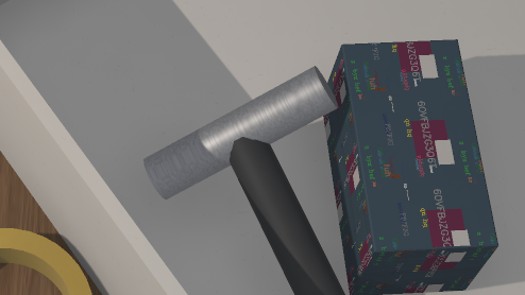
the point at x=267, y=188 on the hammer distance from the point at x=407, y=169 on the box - 7.6 cm.
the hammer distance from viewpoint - 83.4 cm.
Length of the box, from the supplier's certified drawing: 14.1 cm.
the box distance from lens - 82.2 cm.
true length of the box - 14.1 cm.
